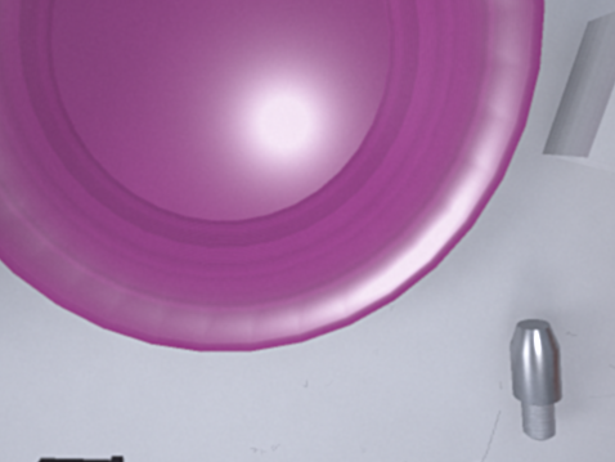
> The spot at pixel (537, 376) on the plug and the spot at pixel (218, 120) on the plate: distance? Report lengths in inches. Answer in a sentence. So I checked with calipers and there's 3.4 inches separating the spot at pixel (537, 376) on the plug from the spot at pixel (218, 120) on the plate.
As the crow flies, the spot at pixel (537, 376) on the plug to the spot at pixel (218, 120) on the plate is 3.4 inches.
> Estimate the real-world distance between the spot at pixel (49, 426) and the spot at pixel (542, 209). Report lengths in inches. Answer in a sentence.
Measured in 3D, the distance from the spot at pixel (49, 426) to the spot at pixel (542, 209) is 4.9 inches.
